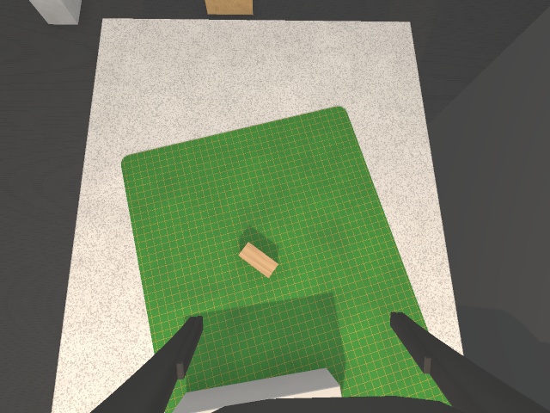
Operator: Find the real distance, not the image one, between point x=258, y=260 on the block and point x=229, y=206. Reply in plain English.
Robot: In the real scene, point x=258, y=260 on the block and point x=229, y=206 are separated by 9.2 cm, point to point.
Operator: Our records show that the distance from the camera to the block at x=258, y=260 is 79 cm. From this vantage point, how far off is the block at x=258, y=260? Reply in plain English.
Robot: The scene depth at the block at x=258, y=260 is 79 cm.
